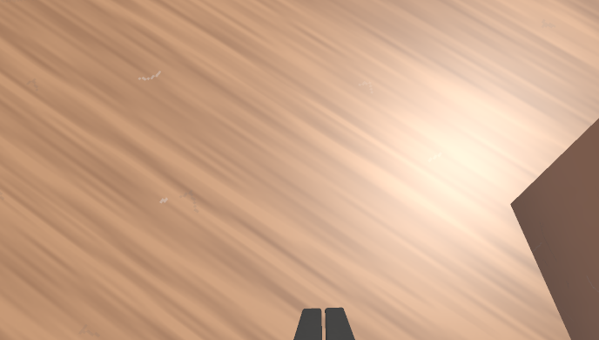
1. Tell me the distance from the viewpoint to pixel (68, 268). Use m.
approximately 0.152 m
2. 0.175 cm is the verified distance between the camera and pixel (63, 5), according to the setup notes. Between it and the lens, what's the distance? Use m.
0.175 cm can't be right. It looks like about 0.175 m.
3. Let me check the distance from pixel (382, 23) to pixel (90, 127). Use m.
approximately 0.082 m
